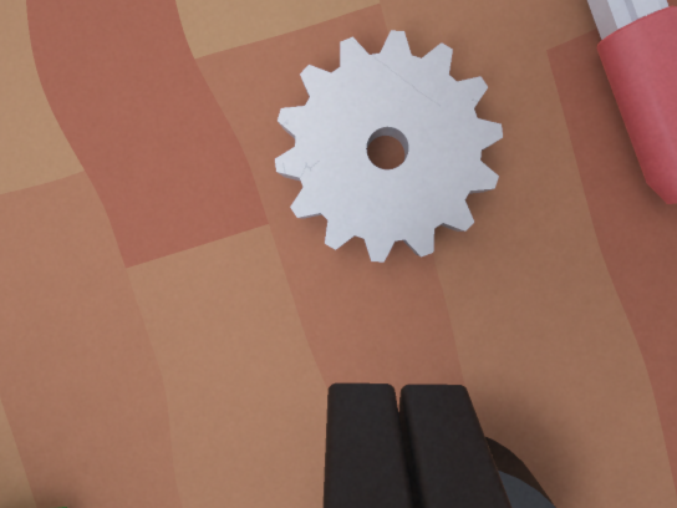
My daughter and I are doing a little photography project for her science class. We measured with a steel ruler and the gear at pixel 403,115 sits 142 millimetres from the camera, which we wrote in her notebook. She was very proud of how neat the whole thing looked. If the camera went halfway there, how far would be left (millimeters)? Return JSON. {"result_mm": 71}
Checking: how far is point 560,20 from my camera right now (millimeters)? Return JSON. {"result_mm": 151}
